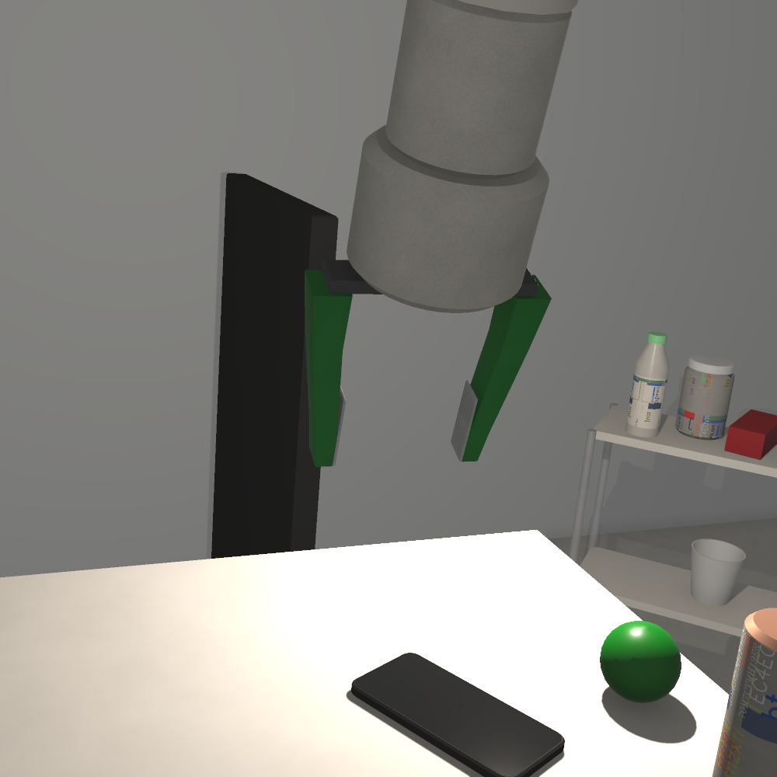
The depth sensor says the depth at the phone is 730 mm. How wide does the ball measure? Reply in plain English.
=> For the ball, the width is 60 mm.
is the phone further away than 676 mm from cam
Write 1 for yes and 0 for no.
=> 1
